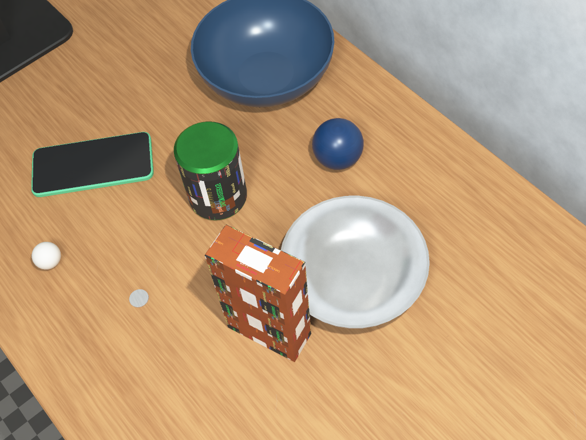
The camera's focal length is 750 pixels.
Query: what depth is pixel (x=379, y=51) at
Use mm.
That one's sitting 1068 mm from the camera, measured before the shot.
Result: 1068 mm.
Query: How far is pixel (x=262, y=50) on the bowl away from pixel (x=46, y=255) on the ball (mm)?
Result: 311 mm.
